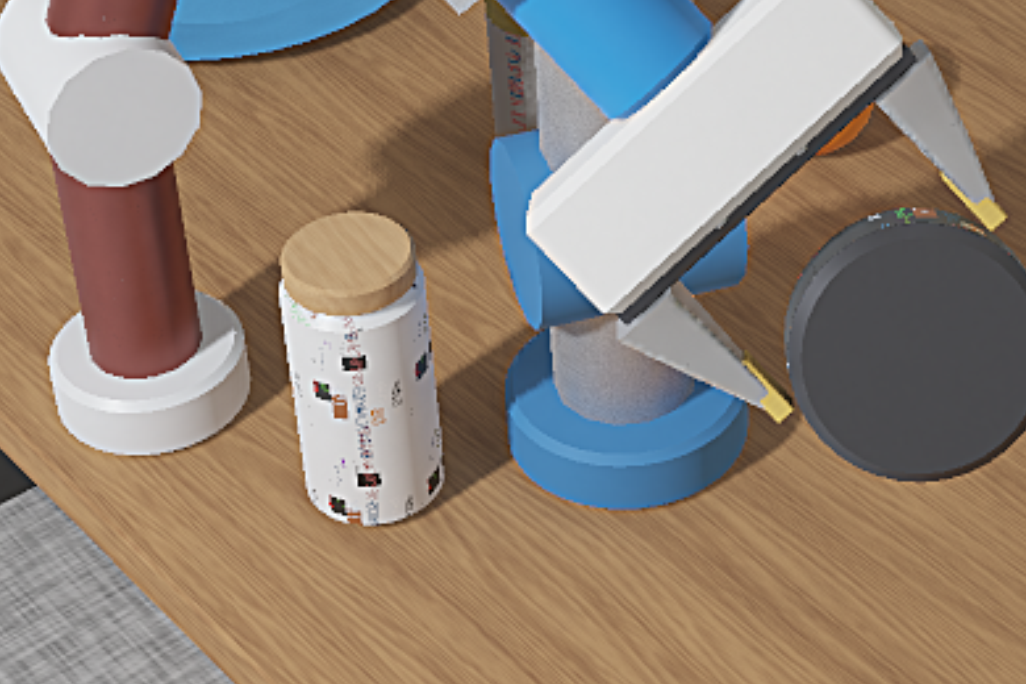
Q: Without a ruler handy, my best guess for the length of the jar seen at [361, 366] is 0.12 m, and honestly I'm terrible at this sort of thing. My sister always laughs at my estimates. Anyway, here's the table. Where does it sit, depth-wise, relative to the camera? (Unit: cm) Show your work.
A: Actual size ≈ 14.8 cm
Edges: (344, 213), (376, 522)
Size in pixels = sqrt((376 - 344)^2 + (522 - 213)^2) = 311 px
Focal length ≈ 2840 px
Depth = focal length * actual size / size in pixels = 2840 * 14.8 / 311 = 135.2 cm
